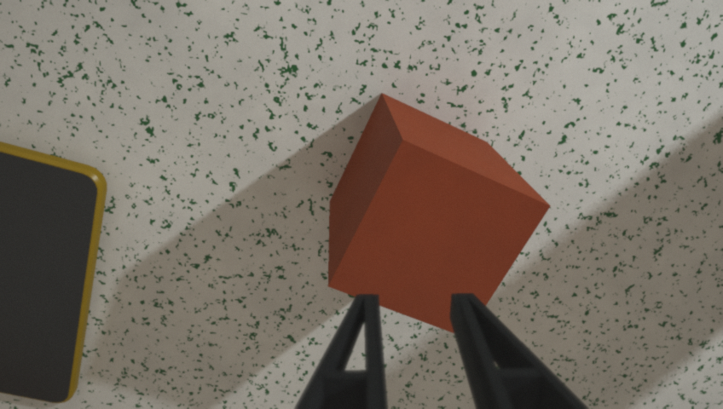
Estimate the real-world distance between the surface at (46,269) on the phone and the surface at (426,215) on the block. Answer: In the real scene, the surface at (46,269) on the phone and the surface at (426,215) on the block are separated by 19.9 cm, point to point.
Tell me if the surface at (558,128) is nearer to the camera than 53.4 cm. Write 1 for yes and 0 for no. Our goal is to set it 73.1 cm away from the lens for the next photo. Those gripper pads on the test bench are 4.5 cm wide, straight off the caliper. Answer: 1
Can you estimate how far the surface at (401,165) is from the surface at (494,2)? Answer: The 3D distance between the surface at (494,2) and the surface at (401,165) comes to 10.5 cm.
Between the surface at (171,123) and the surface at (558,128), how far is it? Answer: The Euclidean distance from the surface at (558,128) to the surface at (171,123) measures 18.4 cm.
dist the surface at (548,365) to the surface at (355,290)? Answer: Straight-line distance, the surface at (548,365) to the surface at (355,290): 17.8 cm.
